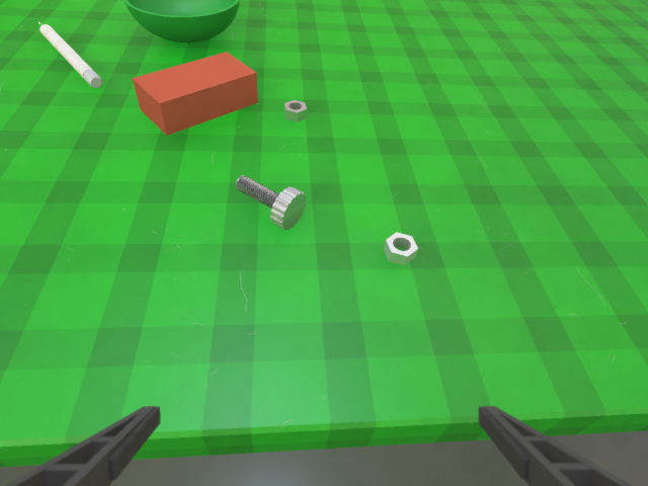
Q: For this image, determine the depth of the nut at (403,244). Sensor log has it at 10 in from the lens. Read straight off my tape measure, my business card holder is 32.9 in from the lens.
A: 10 in.
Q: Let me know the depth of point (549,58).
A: 17.9 in.
